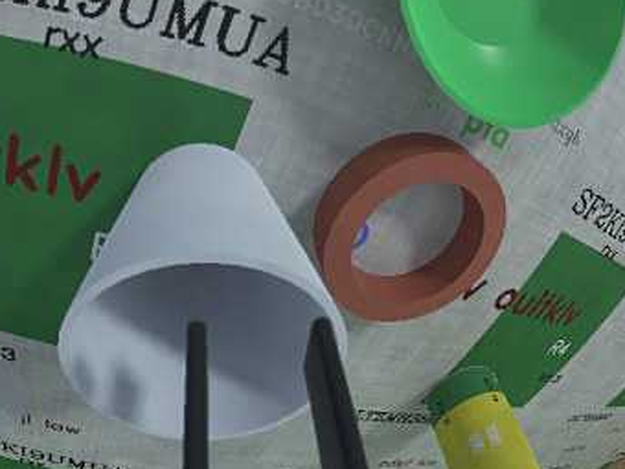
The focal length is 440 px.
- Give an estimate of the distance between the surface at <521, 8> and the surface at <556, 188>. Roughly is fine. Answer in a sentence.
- The distance is about 12 centimeters.
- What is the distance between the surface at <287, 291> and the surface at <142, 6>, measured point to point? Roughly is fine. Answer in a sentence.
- It comes to 13 centimeters.
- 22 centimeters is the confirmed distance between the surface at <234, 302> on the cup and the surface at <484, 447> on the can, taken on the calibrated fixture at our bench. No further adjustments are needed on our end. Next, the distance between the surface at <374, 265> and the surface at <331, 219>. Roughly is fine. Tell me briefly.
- 6 centimeters
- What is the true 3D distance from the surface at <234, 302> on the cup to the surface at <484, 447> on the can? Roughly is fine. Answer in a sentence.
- It's 22 centimeters, as stated.
